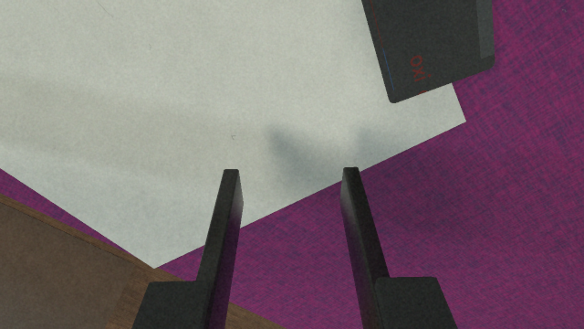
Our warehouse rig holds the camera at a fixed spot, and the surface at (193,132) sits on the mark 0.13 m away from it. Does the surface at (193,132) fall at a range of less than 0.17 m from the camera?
yes
